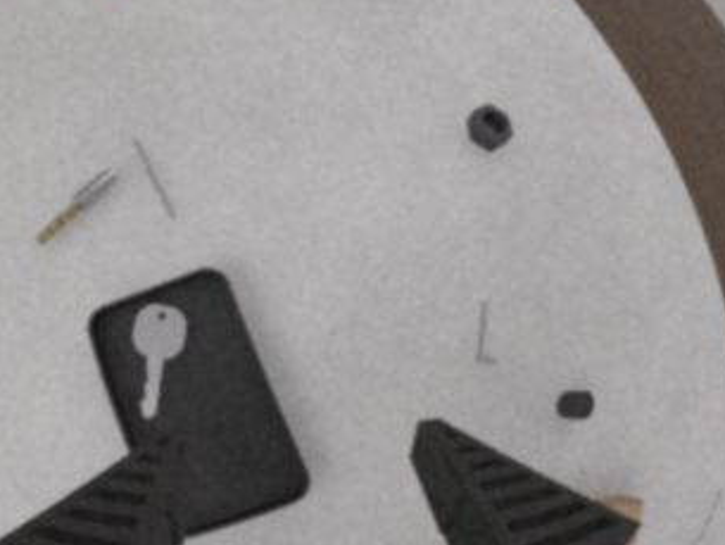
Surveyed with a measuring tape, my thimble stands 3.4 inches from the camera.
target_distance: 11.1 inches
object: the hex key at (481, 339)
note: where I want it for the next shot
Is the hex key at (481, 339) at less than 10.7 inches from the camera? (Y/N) Y
